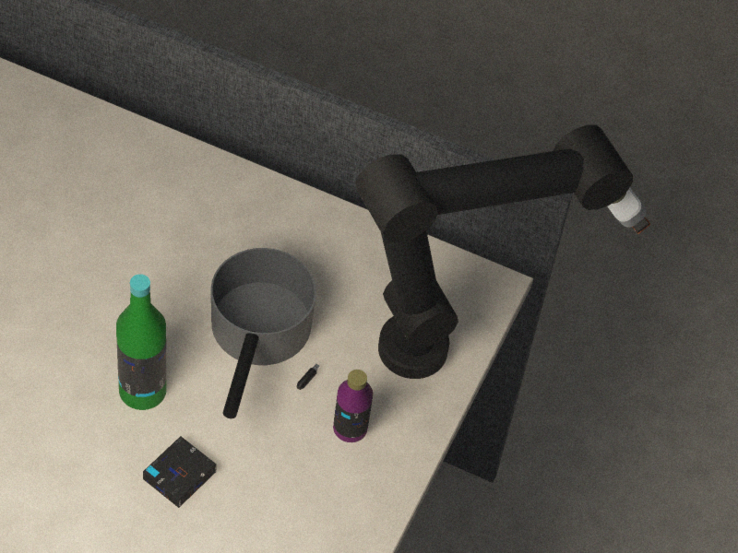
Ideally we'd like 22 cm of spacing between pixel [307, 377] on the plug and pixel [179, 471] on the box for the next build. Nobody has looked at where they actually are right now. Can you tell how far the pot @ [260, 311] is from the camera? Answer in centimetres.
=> Approx. 325 centimeters
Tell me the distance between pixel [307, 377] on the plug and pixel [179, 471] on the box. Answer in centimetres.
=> Approx. 27 centimeters
